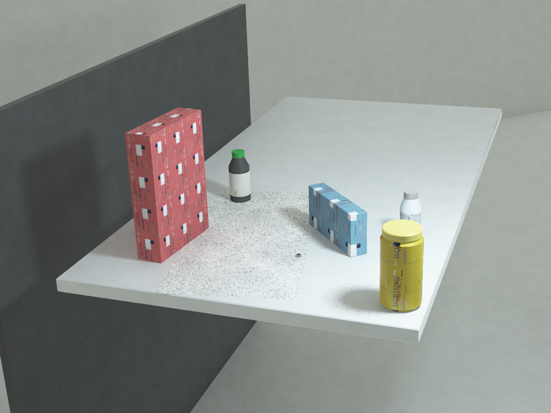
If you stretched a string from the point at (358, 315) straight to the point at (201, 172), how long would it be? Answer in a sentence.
Taking depth into account, the point at (358, 315) and the point at (201, 172) are 1.7 ft apart.
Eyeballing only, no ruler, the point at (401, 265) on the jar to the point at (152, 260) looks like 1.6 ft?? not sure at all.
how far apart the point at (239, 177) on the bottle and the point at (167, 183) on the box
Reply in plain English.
Straight-line distance, the point at (239, 177) on the bottle to the point at (167, 183) on the box: 1 ft.
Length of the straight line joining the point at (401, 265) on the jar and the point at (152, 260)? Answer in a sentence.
Taking depth into account, the point at (401, 265) on the jar and the point at (152, 260) are 1.8 ft apart.
